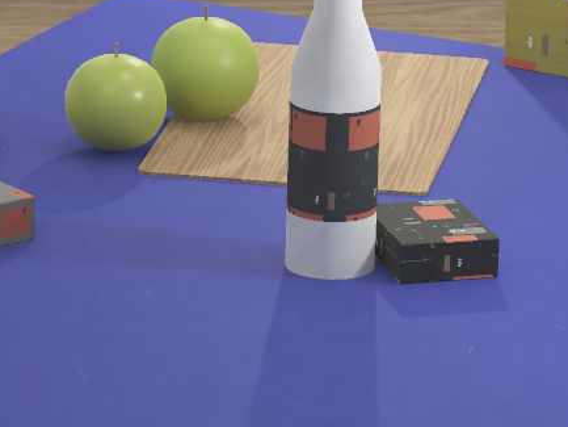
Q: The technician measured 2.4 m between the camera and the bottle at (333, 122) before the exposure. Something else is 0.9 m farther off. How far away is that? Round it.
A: That would be 3.3 m.
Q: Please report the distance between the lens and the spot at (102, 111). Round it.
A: That's 2.6 m.
